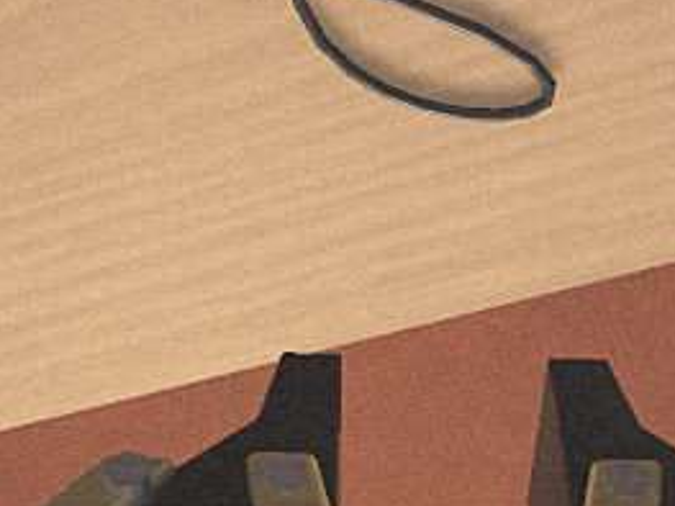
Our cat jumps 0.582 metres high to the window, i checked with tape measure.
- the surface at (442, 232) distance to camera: 0.411 metres
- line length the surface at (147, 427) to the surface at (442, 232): 1.372 metres
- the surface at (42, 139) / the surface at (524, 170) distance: 0.157 metres
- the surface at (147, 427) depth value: 1.727 metres
